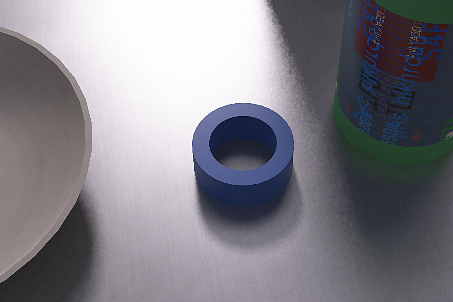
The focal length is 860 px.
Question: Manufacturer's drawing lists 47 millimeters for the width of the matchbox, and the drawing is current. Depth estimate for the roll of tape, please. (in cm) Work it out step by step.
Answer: Actual span ≈ 4.7 cm
Endpoints: (193, 155), (293, 155)
Span in the image = 293 - 193 = 100 px
Distance = focal length * actual span / span in the image = 860 * 4.7 / 100 = 40.4 cm
